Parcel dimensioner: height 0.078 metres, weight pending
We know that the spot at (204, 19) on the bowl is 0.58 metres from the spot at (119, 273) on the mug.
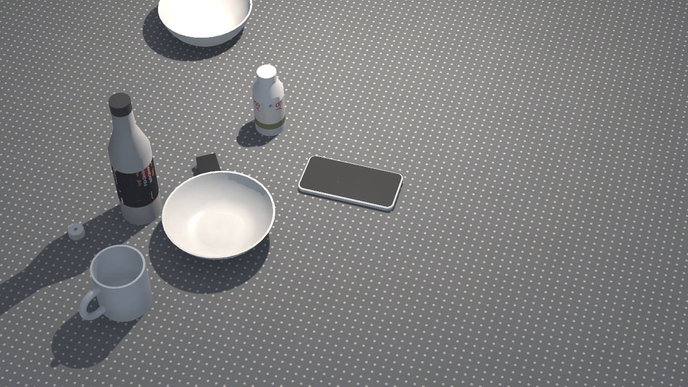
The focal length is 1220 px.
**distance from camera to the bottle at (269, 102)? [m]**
approx. 1.93 metres

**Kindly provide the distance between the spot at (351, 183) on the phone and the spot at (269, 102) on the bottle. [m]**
approx. 0.18 metres

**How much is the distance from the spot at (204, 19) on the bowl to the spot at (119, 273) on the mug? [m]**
0.58 metres

